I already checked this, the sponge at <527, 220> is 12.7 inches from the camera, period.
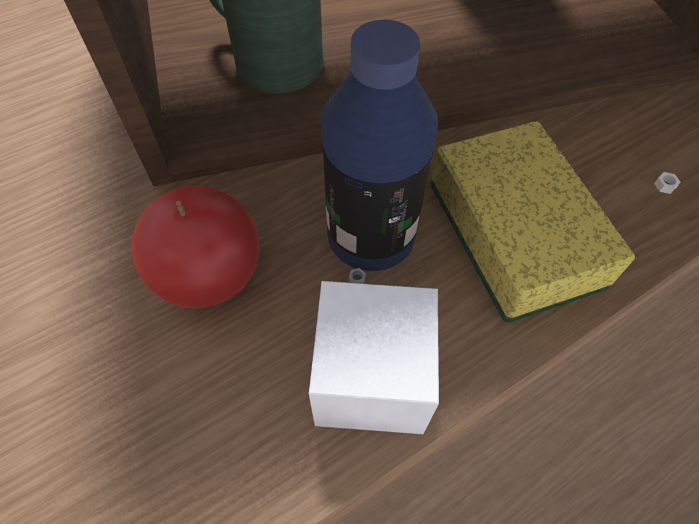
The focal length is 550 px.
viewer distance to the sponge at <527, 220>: 12.7 inches
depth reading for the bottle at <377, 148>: 10.1 inches
